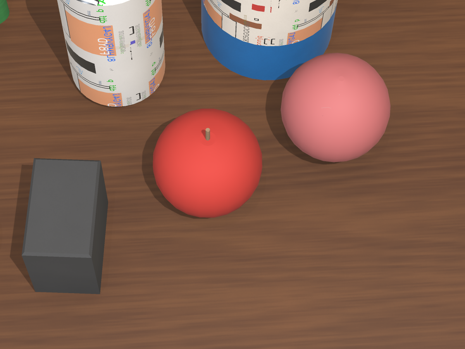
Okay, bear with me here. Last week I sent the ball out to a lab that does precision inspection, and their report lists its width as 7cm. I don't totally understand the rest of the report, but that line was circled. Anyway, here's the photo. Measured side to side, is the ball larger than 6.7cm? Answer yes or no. Yes
